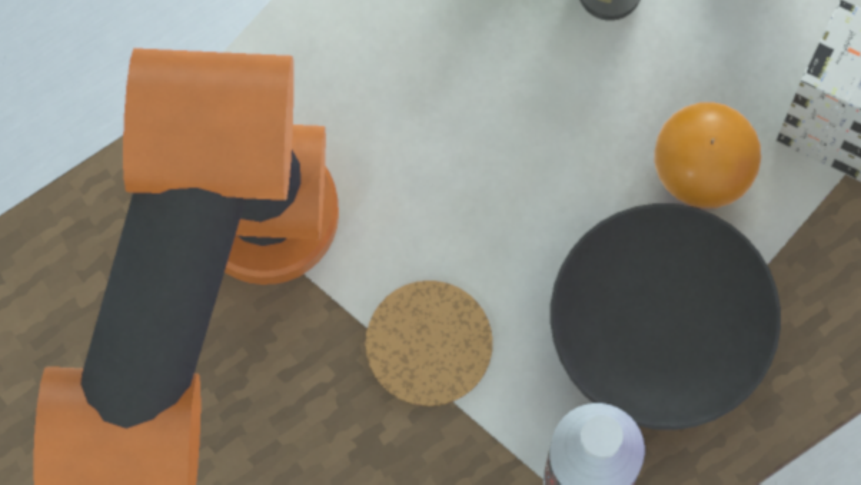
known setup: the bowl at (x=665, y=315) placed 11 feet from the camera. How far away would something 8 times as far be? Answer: 88 feet.
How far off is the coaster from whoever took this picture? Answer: Approximately 11 feet.
